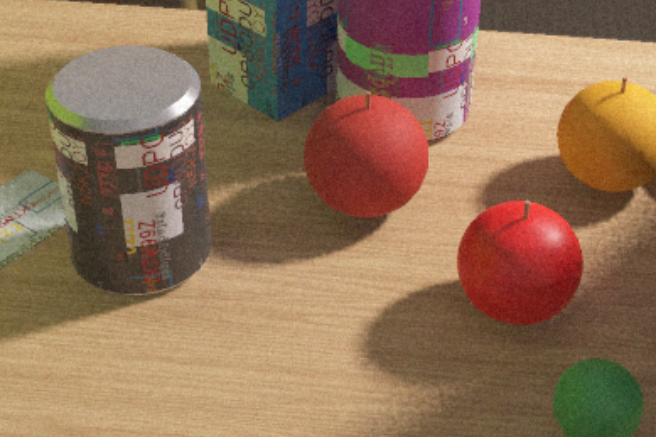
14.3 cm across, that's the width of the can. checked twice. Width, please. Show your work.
Physical size = 14.3 cm, as given
So the width is 14.3 cm.
